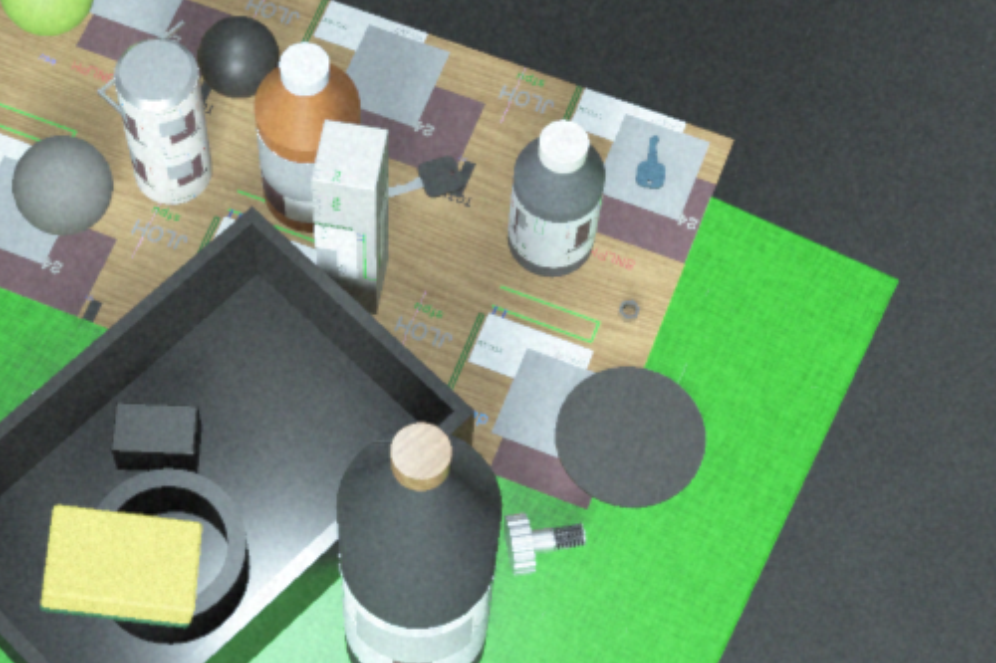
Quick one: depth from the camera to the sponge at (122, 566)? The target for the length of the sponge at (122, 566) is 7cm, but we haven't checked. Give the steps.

Real span ~ 8.9 cm
Edges: (46, 557), (196, 575)
Span in the image = sqrt((196 - 46)**2 + (575 - 557)**2) = 151 px
Focal length ~ 2250 px
Depth = focal length * real span / span in the image = 2250 * 8.9 / 151 = 132.6 cm
